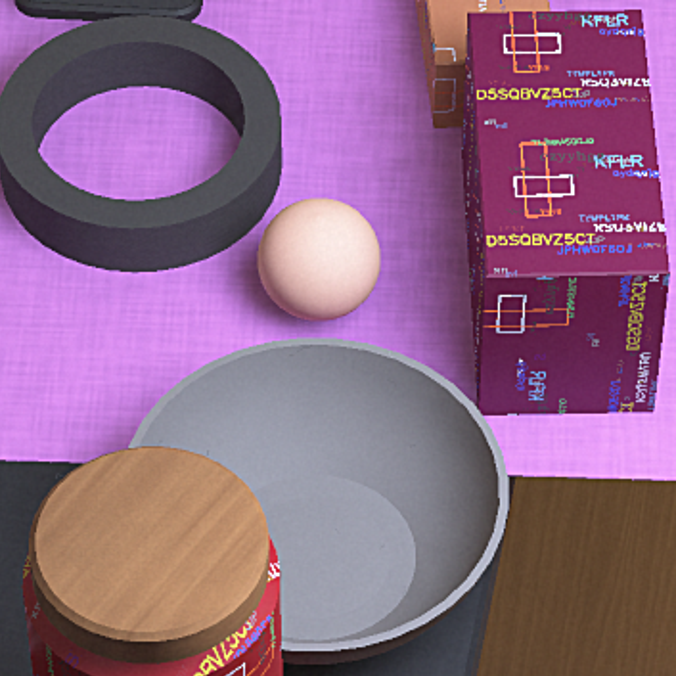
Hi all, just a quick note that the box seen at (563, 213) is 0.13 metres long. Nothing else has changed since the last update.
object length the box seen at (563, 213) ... 0.13 metres
